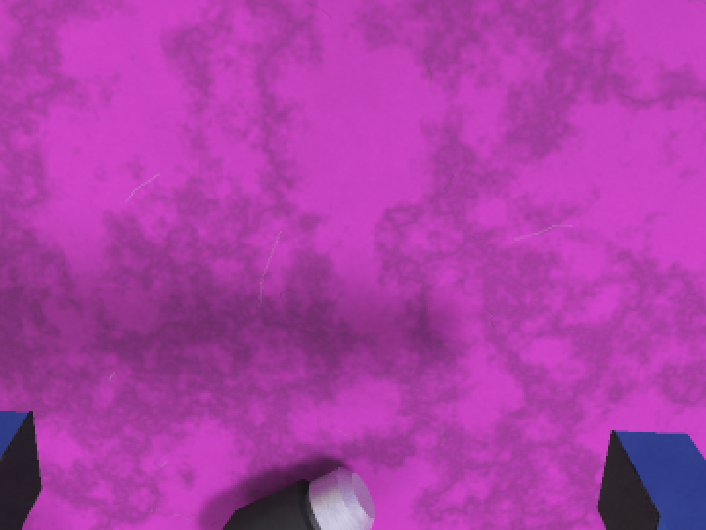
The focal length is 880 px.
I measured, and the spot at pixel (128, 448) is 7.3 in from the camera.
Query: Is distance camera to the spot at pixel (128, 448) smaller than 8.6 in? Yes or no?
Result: Yes
